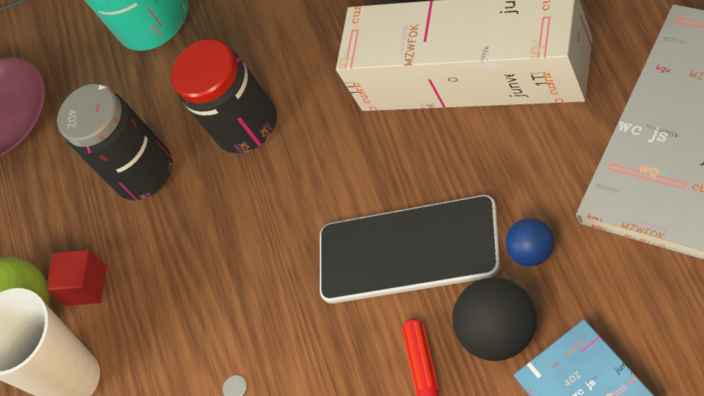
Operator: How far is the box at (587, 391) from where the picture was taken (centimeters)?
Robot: 108.4 cm
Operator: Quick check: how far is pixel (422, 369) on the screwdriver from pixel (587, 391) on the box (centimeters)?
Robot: 13.9 cm
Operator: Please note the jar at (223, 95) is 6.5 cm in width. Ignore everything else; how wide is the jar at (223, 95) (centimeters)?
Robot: 6.5 cm
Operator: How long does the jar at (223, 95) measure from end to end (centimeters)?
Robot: 11.6 cm
